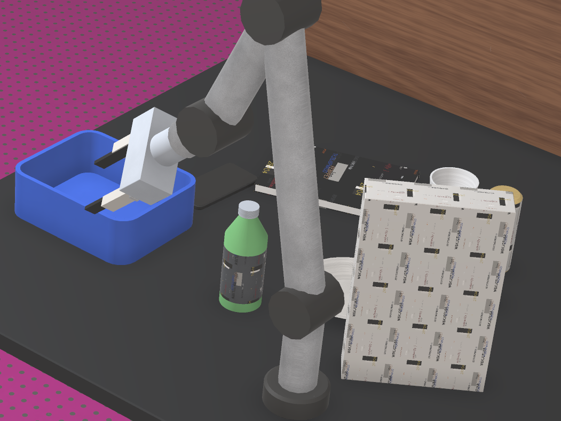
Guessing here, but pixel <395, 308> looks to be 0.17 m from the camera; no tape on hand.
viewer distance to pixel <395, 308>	2.5 m
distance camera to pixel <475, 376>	2.55 m
